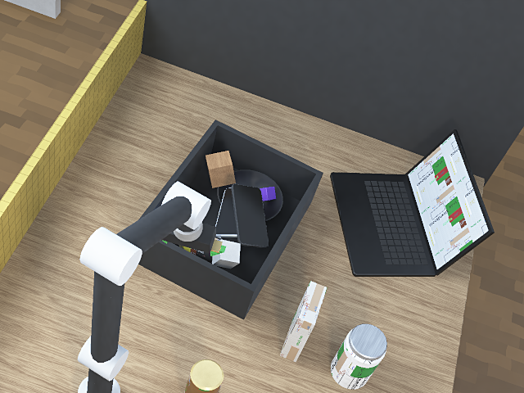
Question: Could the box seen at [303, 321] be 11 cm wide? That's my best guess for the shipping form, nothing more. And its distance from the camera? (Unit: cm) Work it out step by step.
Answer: True span ≈ 4.3 cm
Edge pixels: (294, 317), (313, 326)
Span in the image = sqrt((313 - 294)^2 + (326 - 317)^2) = 21 px
Focal length ≈ 810 px
Depth = focal length * true span / span in the image = 810 * 4.3 / 21 = 165.9 cm
